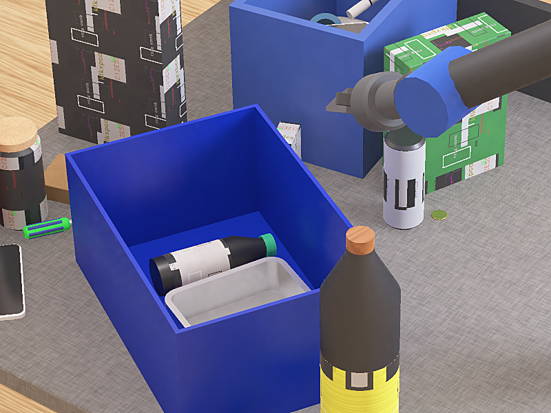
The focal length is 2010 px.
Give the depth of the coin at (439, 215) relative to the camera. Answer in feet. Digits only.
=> 8.7
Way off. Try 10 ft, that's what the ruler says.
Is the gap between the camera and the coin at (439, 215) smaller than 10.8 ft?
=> yes
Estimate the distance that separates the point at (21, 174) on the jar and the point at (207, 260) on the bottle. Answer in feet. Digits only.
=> 1
